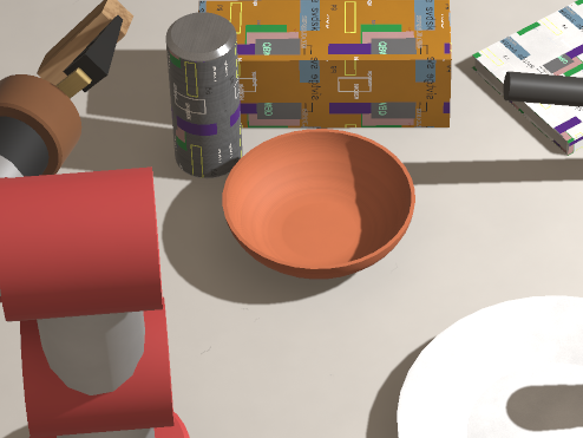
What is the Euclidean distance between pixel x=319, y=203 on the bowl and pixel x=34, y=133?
0.24 m
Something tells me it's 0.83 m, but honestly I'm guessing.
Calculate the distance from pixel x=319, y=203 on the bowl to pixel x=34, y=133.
0.24 m
